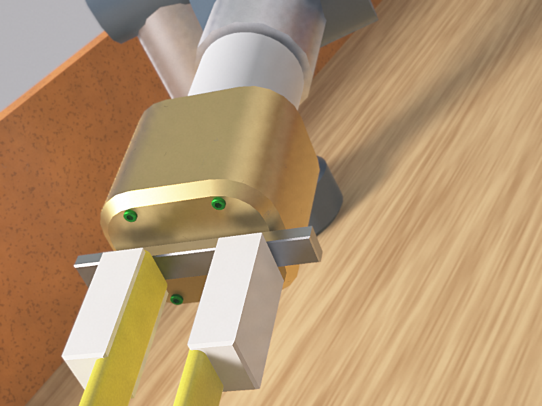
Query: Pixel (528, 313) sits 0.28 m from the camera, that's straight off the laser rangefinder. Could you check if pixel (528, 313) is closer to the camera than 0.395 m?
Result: Yes
